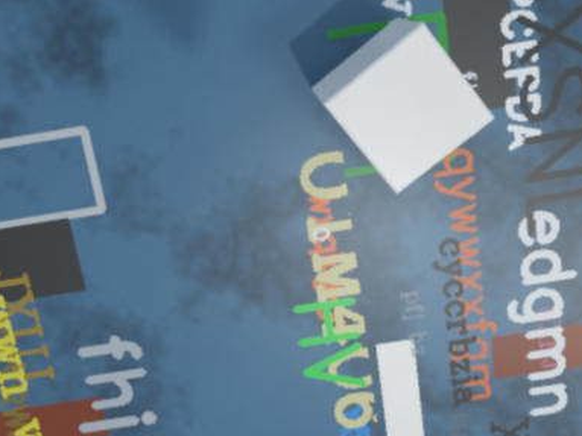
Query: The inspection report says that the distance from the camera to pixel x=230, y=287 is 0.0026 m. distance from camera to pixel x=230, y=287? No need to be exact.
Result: That 0.0026 m doesn't fit this picture. I'd estimate 0.27 m.
